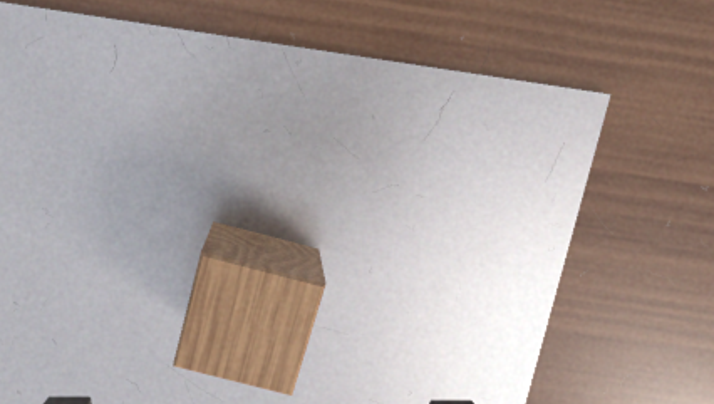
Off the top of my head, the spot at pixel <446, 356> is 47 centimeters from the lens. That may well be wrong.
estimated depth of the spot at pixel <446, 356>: 23.4 centimeters.
